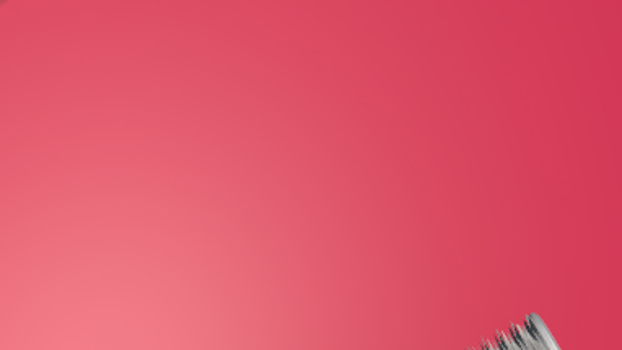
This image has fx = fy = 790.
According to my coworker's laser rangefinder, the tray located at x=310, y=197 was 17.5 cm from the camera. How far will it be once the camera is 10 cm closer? 7.5 cm
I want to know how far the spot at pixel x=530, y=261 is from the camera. 17.8 cm
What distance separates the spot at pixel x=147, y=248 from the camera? 17.7 cm
